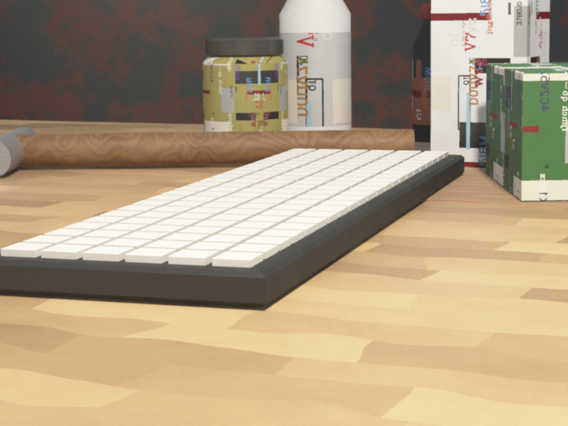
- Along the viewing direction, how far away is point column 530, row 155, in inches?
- 30.8 in
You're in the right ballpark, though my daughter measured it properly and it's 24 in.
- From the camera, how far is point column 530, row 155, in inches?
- 24 in
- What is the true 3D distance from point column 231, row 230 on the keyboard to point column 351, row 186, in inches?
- 5 in
